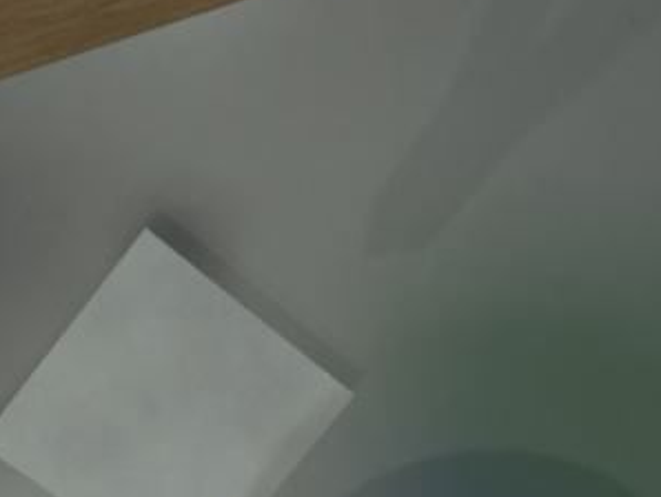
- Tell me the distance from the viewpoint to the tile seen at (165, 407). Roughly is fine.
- 9 inches.
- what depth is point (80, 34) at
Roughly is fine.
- 44 inches.
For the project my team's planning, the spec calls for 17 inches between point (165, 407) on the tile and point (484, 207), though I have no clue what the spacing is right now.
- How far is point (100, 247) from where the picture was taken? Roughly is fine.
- 9 inches.
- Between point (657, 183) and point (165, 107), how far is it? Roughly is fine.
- 7 inches.
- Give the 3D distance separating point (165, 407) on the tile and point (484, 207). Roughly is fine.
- 5 inches.
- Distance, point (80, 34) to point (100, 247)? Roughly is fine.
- 39 inches.
